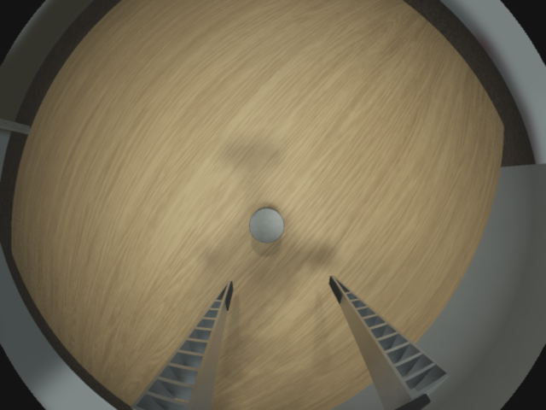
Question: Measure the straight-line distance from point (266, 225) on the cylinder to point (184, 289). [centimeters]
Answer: 12.9 cm

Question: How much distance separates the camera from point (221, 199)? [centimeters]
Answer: 18.6 cm

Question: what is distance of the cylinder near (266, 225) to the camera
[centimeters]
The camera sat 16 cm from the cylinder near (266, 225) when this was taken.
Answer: 16 cm

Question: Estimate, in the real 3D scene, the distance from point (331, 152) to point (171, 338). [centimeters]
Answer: 30.9 cm

